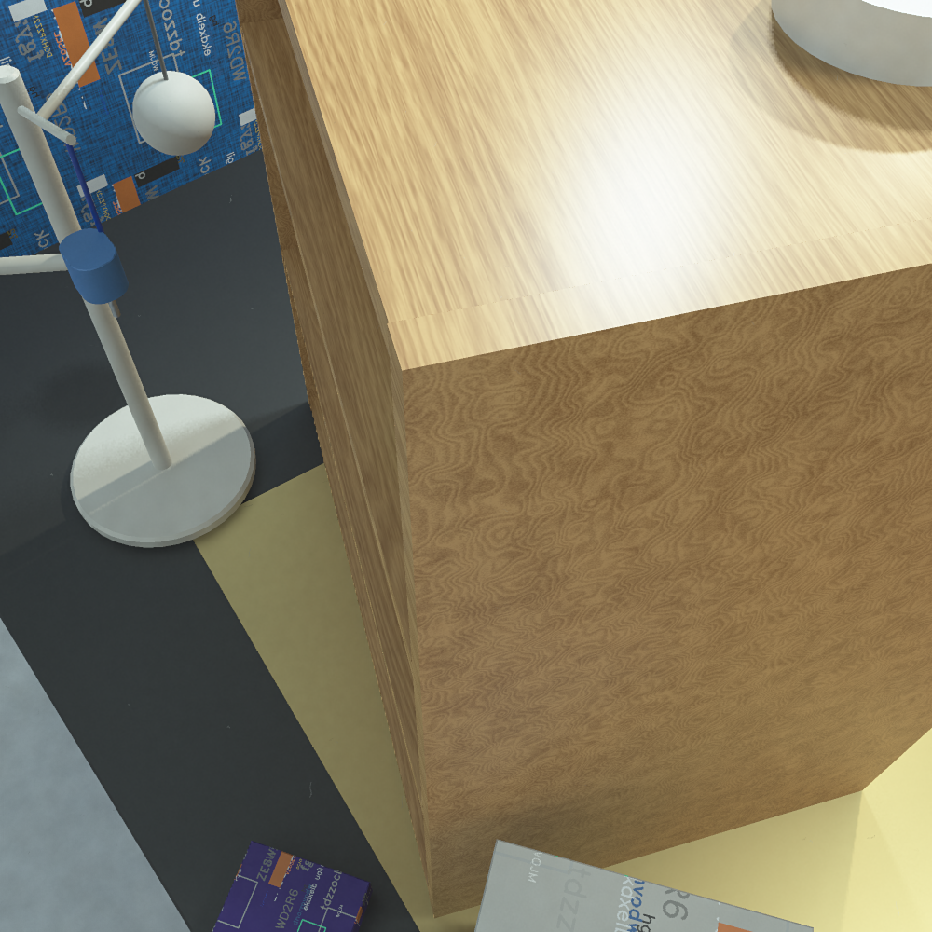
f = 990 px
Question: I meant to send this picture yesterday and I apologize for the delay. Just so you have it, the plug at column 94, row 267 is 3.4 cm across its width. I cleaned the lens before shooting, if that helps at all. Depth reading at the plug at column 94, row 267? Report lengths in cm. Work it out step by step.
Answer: True size ≈ 3.4 cm (from the question)
Edge pixels: (74, 283), (122, 263)
Apparent size = √((122 − 74)² + (283 − 263)²) = 52 px
Distance from the camera = focal length × true size ÷ apparent size = 990 × 3.4 ÷ 52 = 64.7 cm
